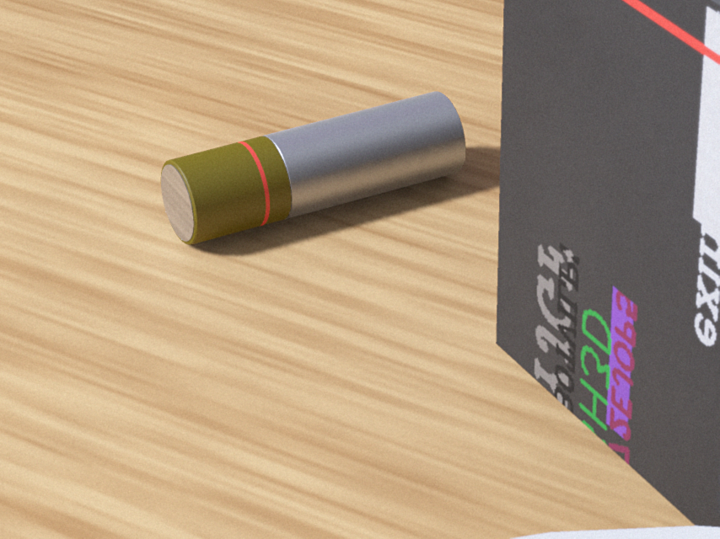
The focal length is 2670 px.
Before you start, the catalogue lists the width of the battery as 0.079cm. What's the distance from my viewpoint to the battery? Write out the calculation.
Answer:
0.079cm can't be right, so I'll go by the picture.
Real size: about 1.4 cm
Edge pixels: (302, 125), (324, 208)
Size in pixels = sqrt((324 - 302)^2 + (208 - 125)^2) = 86 px
Depth = focal length * real size / size in pixels = 2670 * 1.4 / 86 = 43.5 cm
